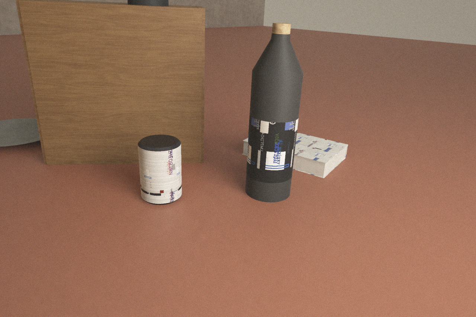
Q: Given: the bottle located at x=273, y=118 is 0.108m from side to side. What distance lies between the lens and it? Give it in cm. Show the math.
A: True size = 10.8 cm (as stated)
Opposite edges: (250, 110), (298, 114)
Apparent size = sqrt((298 - 250)**2 + (114 - 110)**2) = 48 px
Focal length ~ 370 px
Depth = focal length * true size / apparent size = 370 * 10.8 / 48 = 83.3 cm
